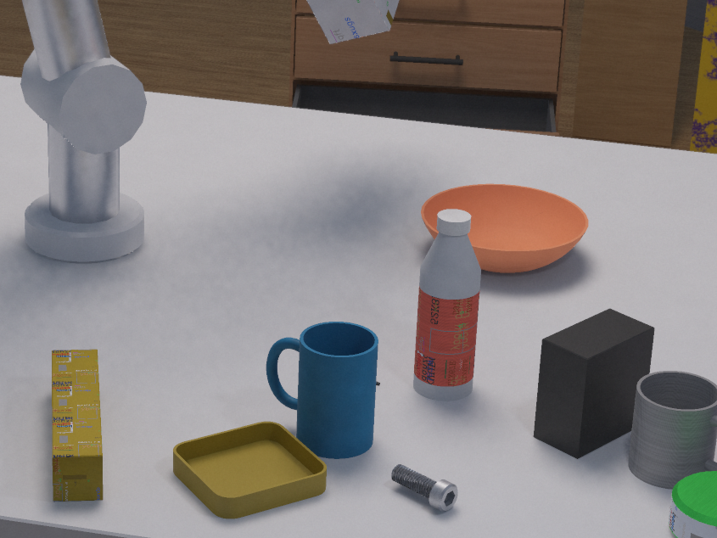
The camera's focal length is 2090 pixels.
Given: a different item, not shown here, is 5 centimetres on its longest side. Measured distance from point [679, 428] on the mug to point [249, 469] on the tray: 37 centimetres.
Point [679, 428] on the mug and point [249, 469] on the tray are 37 centimetres apart.
